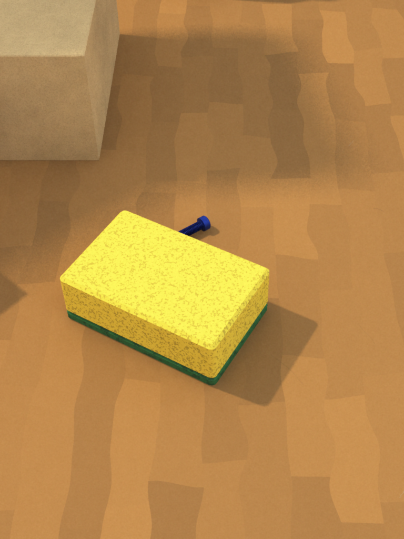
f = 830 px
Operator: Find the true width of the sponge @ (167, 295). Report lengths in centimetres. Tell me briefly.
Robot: Around 7.1 cm across.
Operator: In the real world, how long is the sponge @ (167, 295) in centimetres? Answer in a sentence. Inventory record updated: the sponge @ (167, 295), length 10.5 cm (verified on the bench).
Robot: That's given as 10.5 cm.
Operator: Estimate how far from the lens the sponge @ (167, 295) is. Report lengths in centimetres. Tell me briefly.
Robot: 44.8 cm.
